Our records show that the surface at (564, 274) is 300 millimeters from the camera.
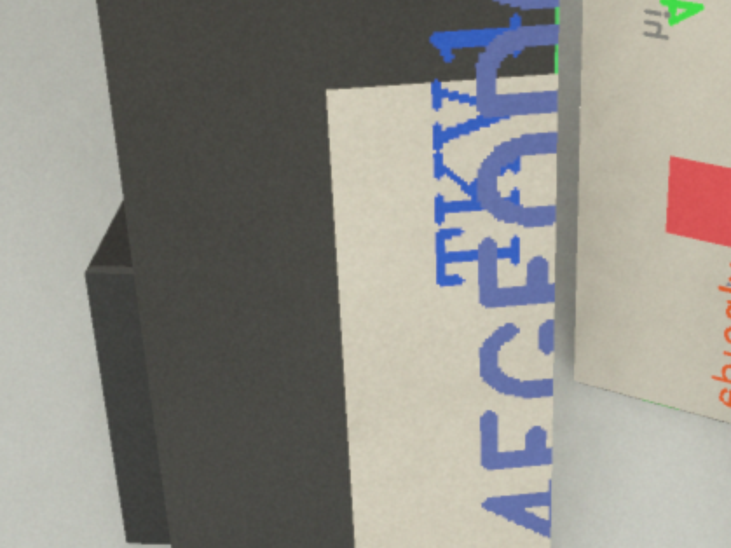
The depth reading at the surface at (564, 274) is 300 millimeters.
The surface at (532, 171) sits 151 millimeters from the camera.
